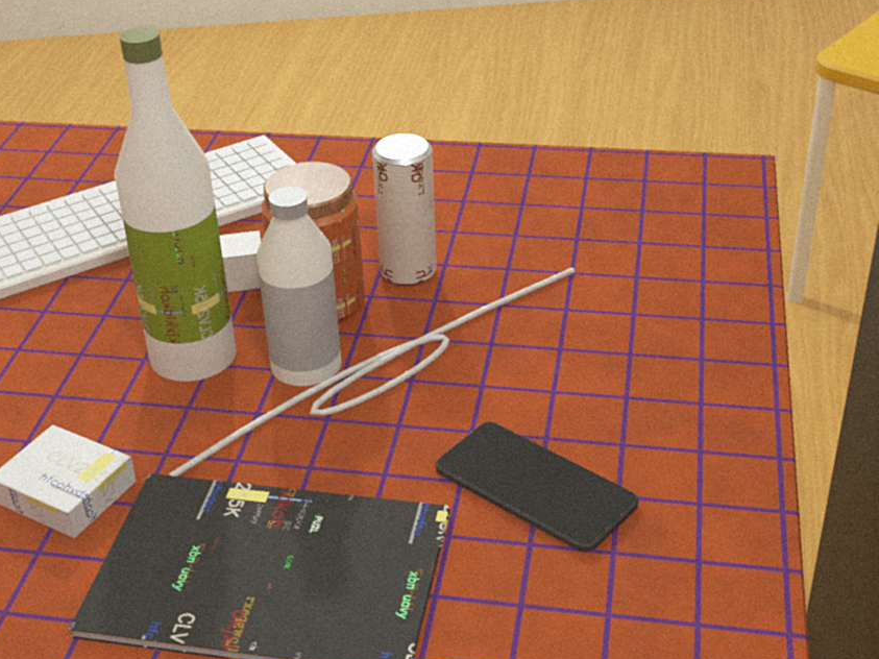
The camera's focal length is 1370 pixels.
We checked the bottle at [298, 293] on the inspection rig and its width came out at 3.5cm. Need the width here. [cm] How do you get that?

Physical span = 3.5 cm (your figure)
No estimate is needed, so the answer is 3.5 cm.
